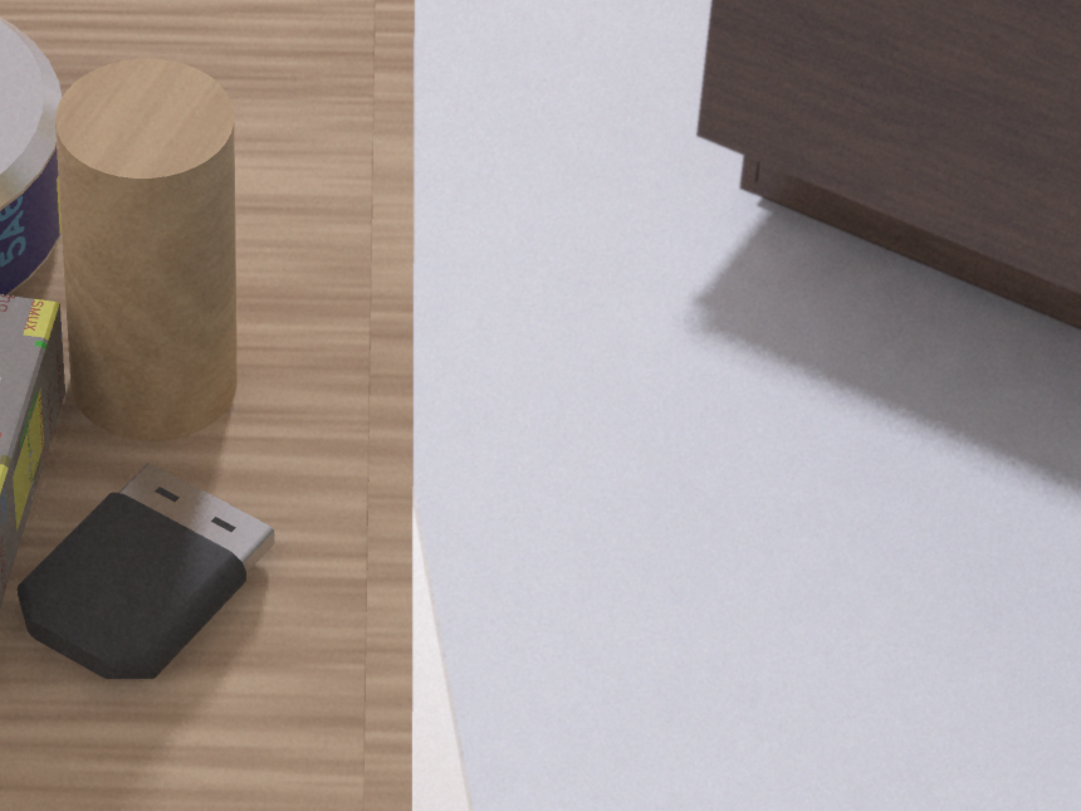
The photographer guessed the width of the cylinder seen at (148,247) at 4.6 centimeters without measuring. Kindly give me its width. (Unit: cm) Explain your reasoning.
Distance from the camera ~ 74.7 cm
Opposite edges: (63, 251), (235, 249)
Size in pixels = sqrt((235 - 63)**2 + (251 - 249)**2) = 172 px
Focal length ~ 3660 px
Physical size = distance from the camera * size in pixels / focal length = 74.7 * 172 / 3660 = 3.5 cm
